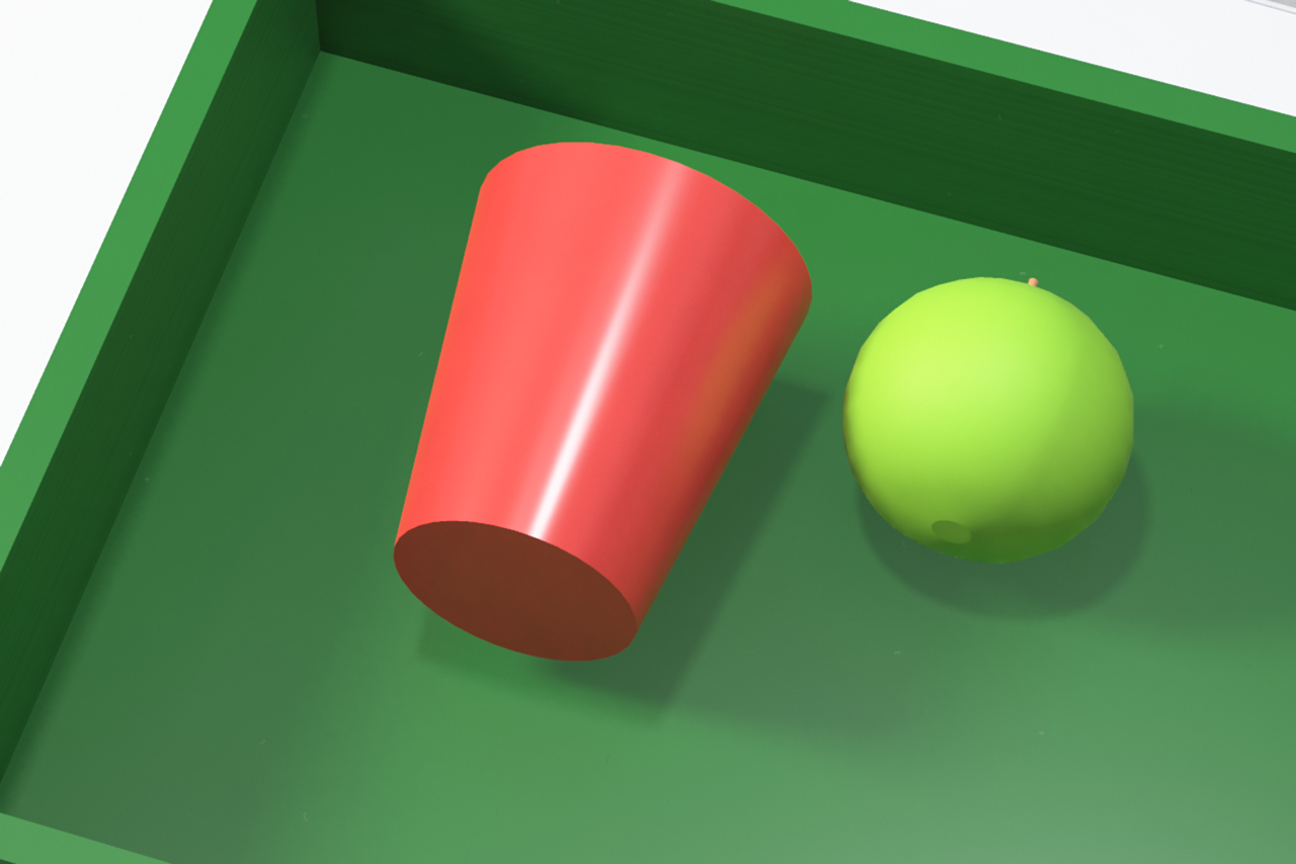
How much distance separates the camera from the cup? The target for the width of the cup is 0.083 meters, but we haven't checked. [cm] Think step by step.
True size ≈ 7.8 cm
Opposite edges: (445, 333), (722, 471)
Size in pixels = √((722 − 445)² + (471 − 333)²) = 309 px
Focal length ≈ 4520 px
Depth = focal length × true size / size in pixels = 4520 × 7.8 / 309 = 114.1 cm
